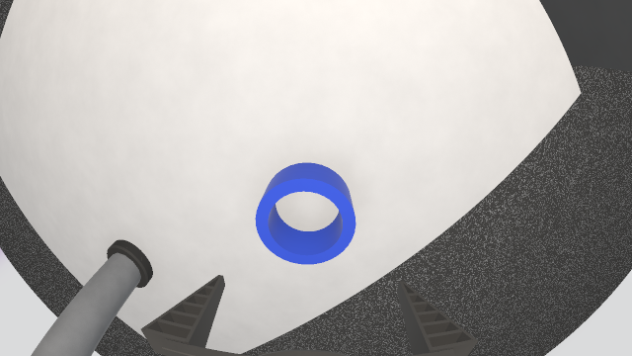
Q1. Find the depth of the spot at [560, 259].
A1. That's 145.1 centimetres.

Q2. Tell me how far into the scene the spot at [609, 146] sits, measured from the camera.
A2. Around 109 centimetres.

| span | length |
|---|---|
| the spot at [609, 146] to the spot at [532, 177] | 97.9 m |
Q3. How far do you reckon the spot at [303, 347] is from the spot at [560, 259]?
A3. My estimate is 224.2 centimetres.

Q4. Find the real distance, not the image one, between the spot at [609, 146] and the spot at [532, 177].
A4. About 97.9 centimetres, going by the photo. Is 97.9 m a typo?

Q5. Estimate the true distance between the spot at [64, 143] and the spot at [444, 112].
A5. 54.7 centimetres

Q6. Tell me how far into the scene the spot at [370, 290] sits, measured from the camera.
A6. I'd estimate 149.5 centimetres.

